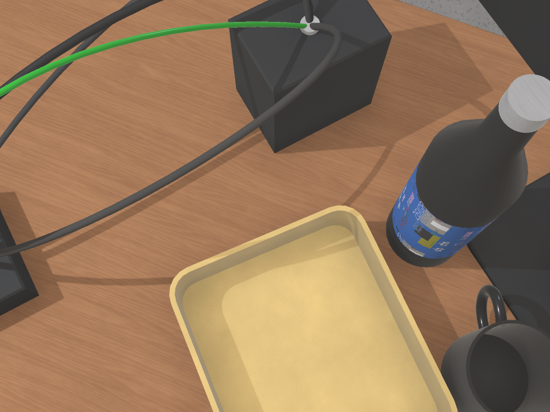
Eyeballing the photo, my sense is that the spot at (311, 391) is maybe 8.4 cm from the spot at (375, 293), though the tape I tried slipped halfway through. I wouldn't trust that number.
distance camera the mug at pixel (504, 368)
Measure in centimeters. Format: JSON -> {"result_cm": 63.4}
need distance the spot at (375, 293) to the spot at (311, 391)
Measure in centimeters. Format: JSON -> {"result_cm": 11.2}
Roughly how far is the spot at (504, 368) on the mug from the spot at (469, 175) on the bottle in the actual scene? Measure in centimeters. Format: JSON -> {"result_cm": 25.7}
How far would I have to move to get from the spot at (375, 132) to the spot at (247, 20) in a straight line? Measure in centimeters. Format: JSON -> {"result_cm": 19.7}
